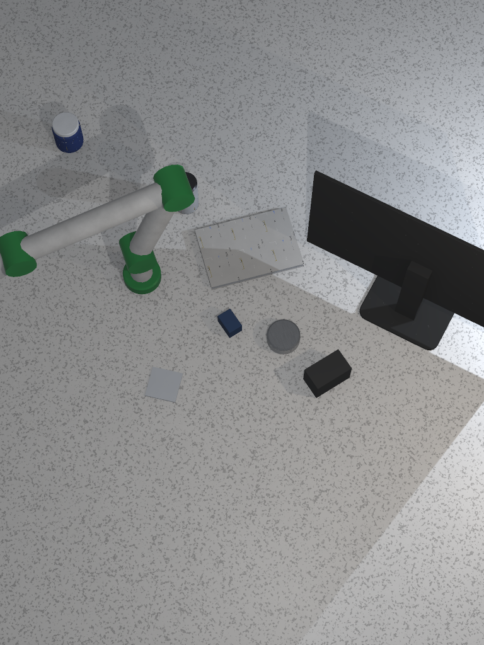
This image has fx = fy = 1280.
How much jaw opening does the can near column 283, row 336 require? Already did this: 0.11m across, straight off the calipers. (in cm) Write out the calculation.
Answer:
True size = 11.0 cm (given)
There's nothing to calculate: the width is 11.0 cm.
